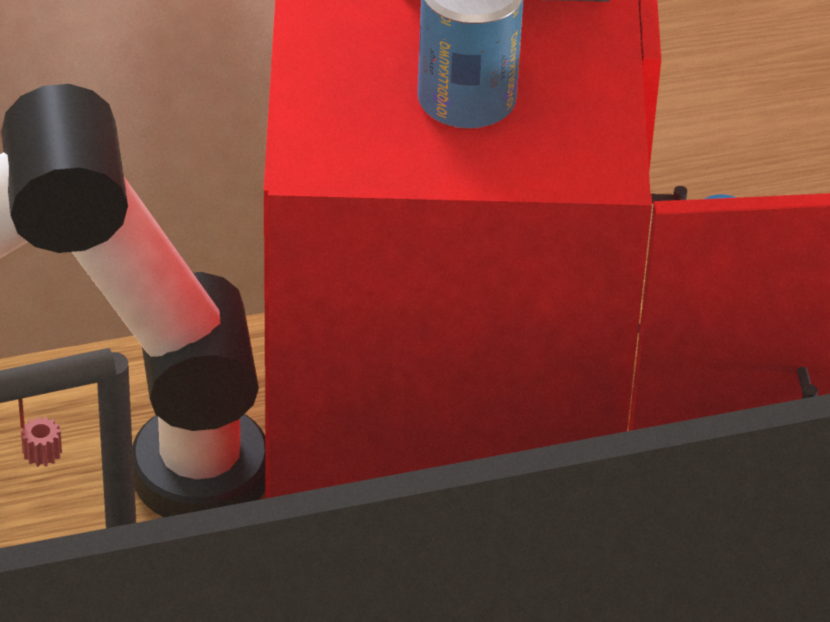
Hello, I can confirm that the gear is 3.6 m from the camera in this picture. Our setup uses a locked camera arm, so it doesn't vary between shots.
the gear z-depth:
3.6 m
